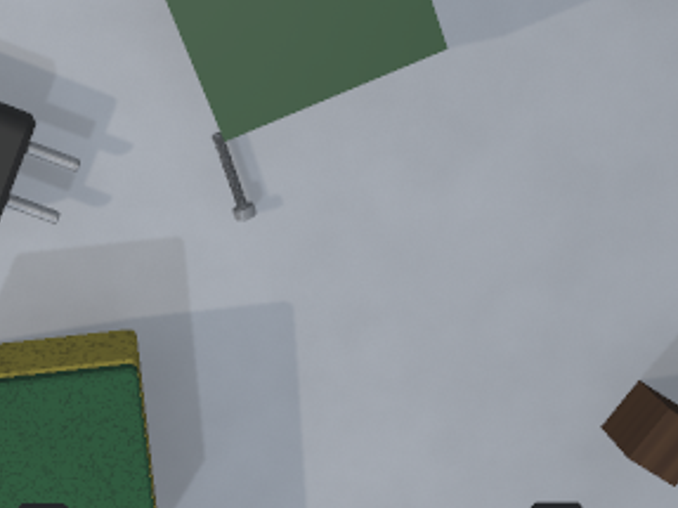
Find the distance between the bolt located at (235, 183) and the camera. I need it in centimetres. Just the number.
35.3
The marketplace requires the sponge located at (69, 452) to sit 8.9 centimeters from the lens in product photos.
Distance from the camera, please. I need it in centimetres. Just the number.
34.2
